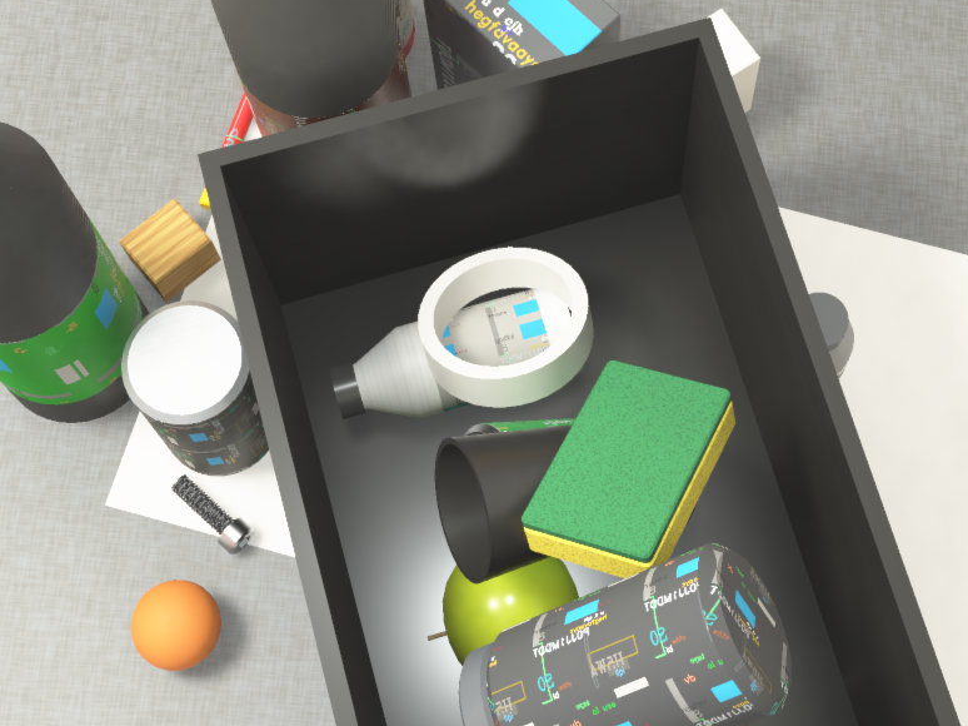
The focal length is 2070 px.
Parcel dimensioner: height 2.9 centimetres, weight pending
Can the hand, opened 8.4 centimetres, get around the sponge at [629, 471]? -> Yes
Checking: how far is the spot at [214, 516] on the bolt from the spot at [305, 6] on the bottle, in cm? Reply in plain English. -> About 31.8 centimetres, straight-line.
